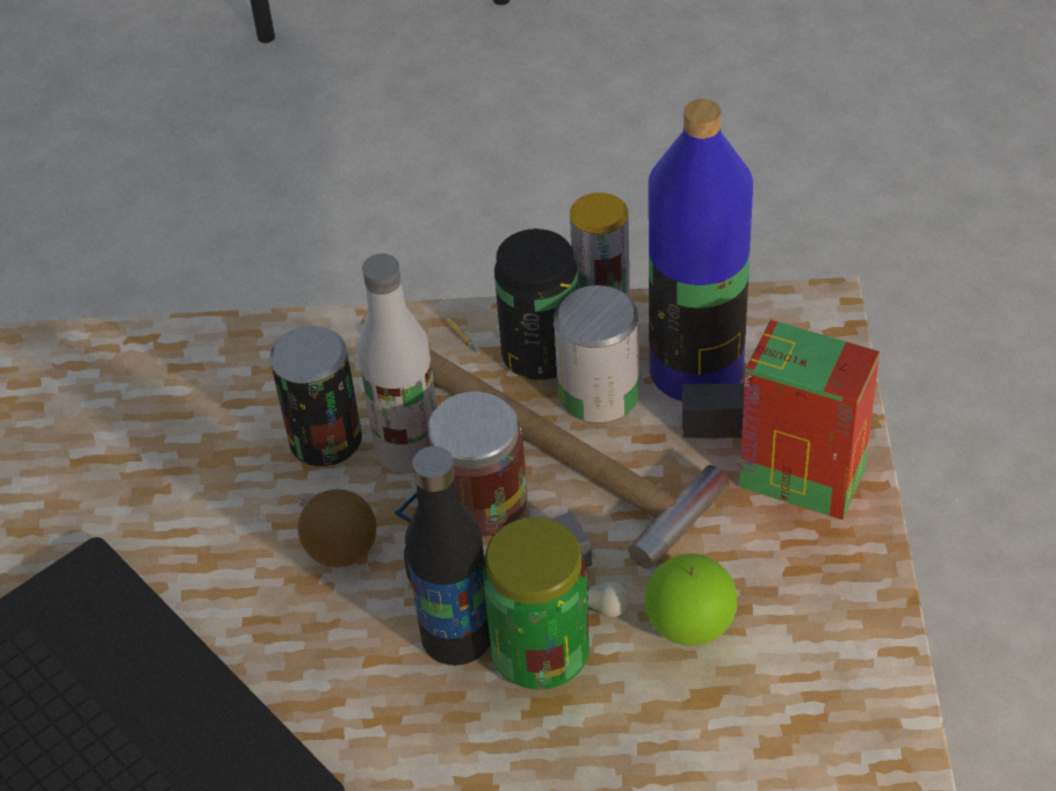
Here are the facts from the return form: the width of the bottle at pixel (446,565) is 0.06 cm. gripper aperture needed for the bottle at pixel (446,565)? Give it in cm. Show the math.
0.06 cm can't be right, so I'll go by the picture.
Distance ≈ 153.9 cm
Edge pixels: (409, 561), (483, 550)
Size in the image = √((483 - 409)² + (561 - 550)²) = 75 px
Focal length ≈ 1980 px
True size = distance × size in the image / focal length = 153.9 × 75 / 1980 = 5.8 cm
